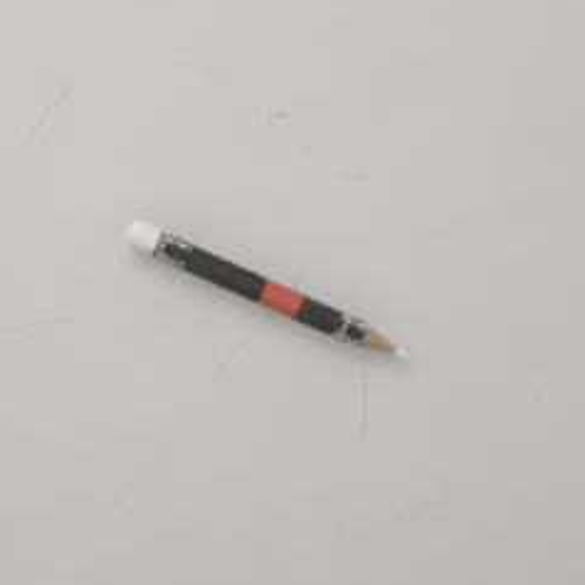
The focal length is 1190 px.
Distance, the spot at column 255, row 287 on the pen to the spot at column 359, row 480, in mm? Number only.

73

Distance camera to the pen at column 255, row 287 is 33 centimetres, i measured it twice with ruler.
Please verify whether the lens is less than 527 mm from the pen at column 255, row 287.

Yes.

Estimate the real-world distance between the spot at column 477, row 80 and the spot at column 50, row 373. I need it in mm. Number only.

144

